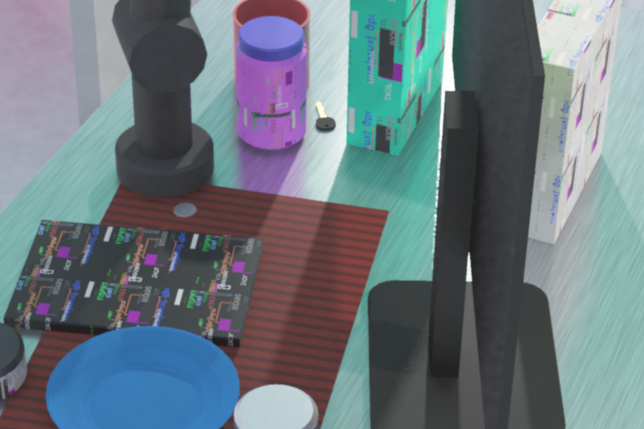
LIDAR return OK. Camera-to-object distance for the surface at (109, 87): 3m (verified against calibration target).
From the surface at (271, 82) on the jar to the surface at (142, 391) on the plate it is 0.39m.
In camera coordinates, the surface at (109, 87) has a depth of 3m.
